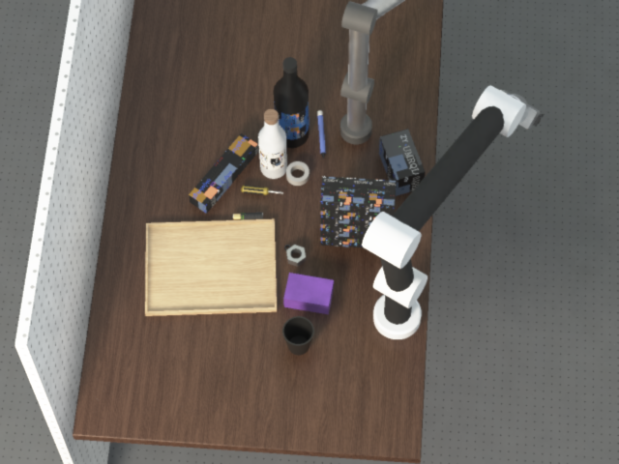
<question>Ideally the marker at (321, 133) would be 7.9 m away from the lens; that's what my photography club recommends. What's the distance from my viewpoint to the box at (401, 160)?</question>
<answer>3.83 m</answer>
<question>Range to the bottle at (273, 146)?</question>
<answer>3.77 m</answer>
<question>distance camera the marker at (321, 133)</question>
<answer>3.93 m</answer>
